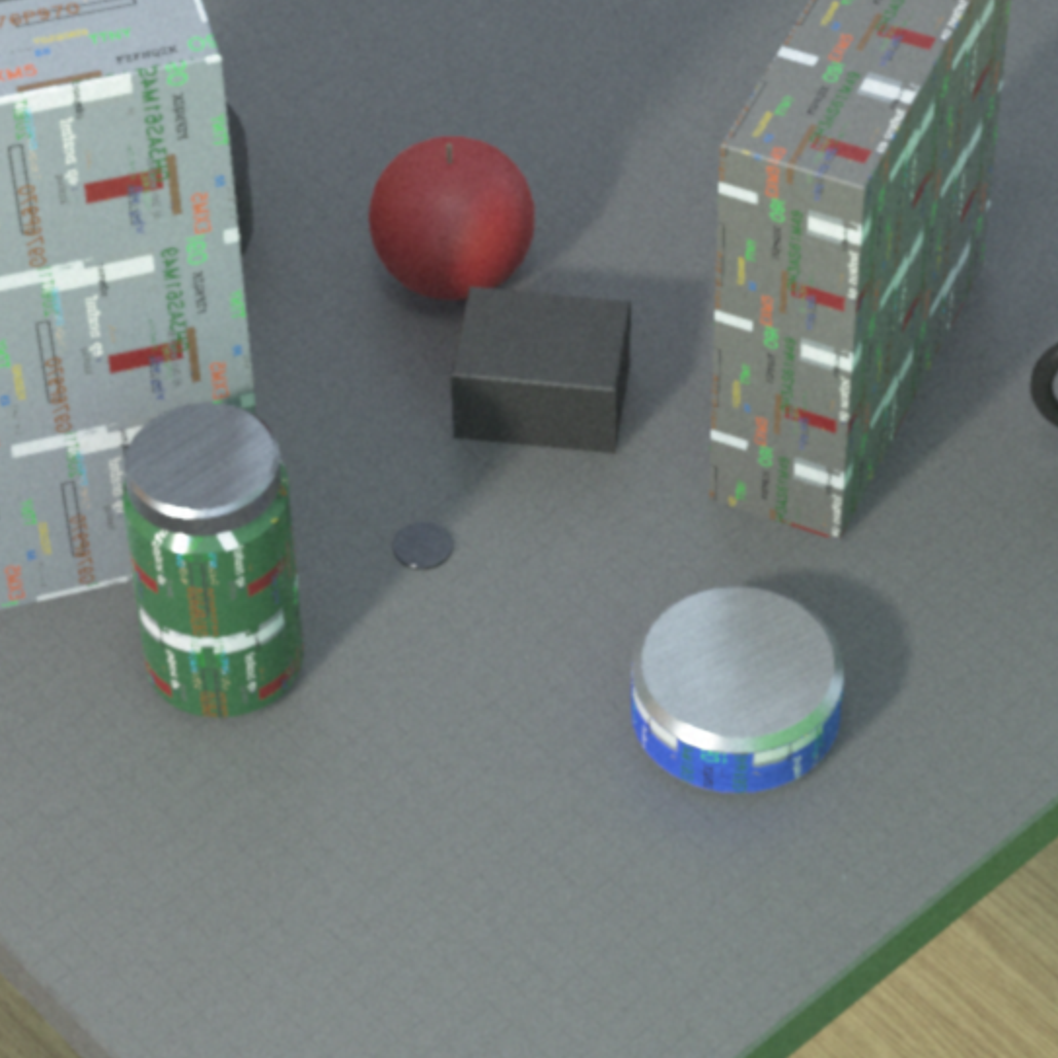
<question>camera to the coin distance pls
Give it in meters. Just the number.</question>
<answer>1.56</answer>
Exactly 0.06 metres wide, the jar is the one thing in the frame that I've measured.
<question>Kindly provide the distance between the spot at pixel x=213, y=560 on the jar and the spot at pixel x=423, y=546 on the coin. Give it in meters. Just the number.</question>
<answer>0.15</answer>
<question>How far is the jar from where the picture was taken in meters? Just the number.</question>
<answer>1.34</answer>
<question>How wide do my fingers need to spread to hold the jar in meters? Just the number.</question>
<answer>0.06</answer>
